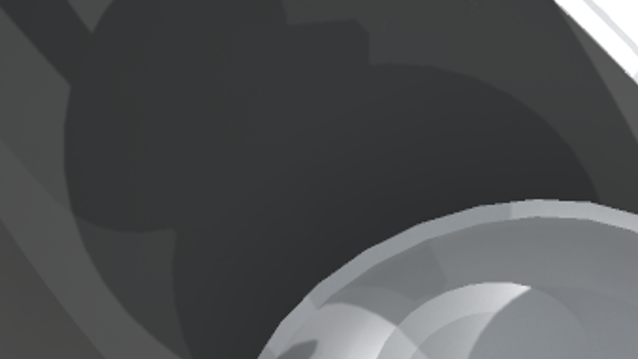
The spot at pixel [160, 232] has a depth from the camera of 13 cm.
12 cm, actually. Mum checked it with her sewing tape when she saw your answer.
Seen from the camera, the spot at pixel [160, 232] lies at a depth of 12 cm.
